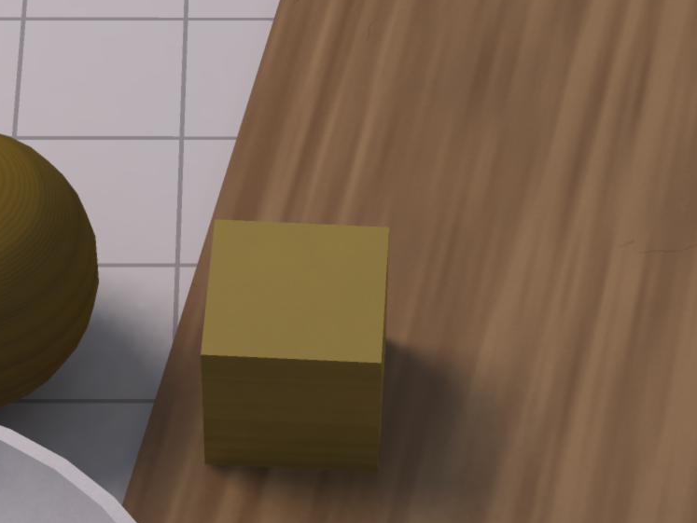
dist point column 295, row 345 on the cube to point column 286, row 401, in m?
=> 0.013 meters.
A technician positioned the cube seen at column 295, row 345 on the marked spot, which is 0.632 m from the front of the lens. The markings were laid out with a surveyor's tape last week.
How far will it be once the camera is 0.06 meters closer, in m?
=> 0.572 meters.
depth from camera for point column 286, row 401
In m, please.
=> 0.64 meters.
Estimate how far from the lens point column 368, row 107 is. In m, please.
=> 0.719 meters.
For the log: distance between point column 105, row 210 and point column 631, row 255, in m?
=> 0.111 meters.
